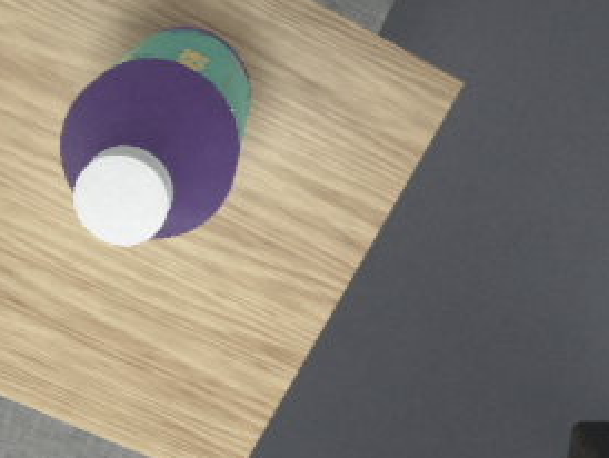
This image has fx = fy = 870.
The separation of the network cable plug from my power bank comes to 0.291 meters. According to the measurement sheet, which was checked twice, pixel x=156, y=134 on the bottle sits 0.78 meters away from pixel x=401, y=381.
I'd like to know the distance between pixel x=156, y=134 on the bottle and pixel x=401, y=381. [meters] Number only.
0.78
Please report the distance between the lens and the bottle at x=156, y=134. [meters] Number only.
0.248
